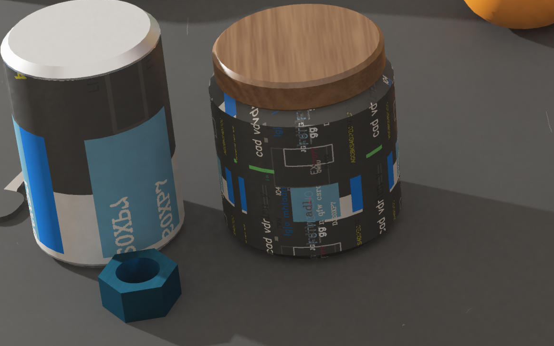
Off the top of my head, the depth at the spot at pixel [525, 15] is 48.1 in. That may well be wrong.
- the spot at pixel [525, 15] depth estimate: 41.8 in.
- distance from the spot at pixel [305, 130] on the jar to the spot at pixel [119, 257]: 4.2 in.
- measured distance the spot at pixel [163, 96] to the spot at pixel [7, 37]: 3 in.
